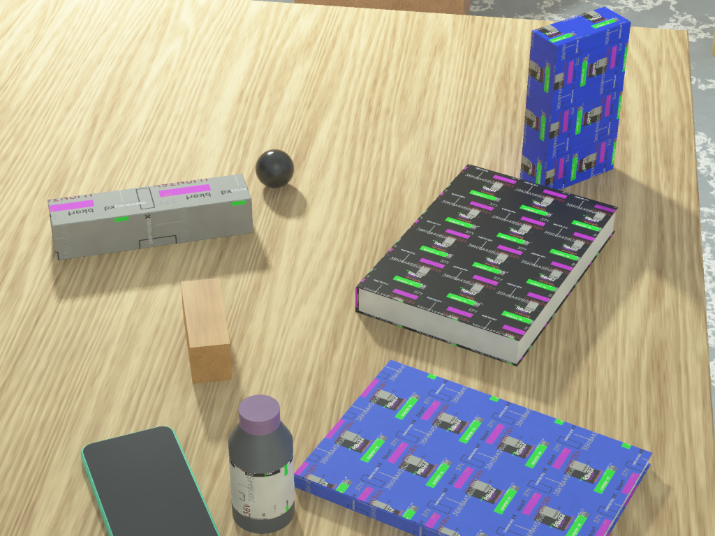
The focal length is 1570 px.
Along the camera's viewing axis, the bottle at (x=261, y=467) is 1.144 metres out.
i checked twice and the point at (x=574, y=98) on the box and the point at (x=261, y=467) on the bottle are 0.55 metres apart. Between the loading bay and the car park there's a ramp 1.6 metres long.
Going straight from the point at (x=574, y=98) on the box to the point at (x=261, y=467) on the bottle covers 0.55 metres.
